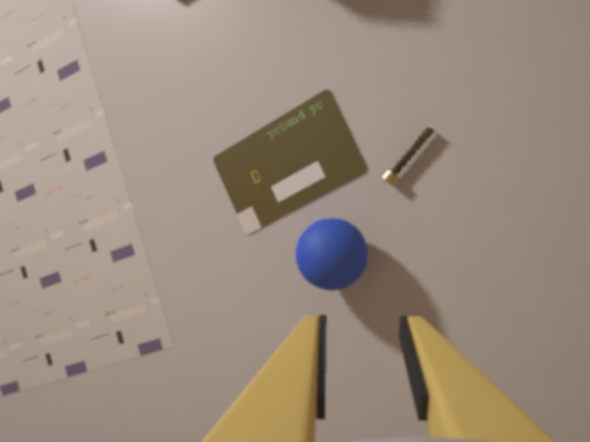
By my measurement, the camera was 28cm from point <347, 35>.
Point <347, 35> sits 28cm from the camera.
